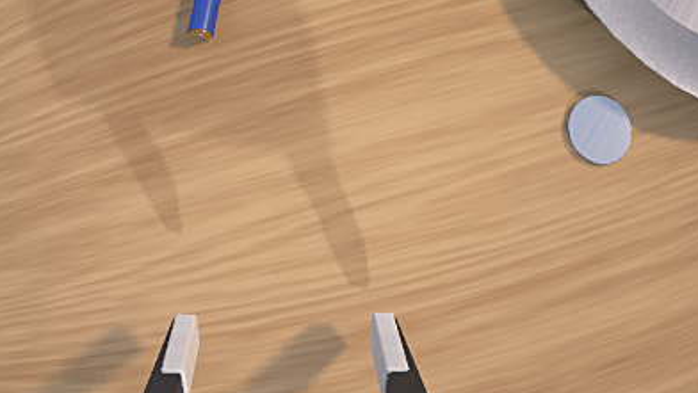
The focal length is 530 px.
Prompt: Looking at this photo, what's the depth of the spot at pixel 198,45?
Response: 19.7 centimetres

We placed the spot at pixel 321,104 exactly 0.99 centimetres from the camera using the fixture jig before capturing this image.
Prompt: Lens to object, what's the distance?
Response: I think there's been a mix-up: it looks like 18.7 centimetres, not 0.99 centimetres.

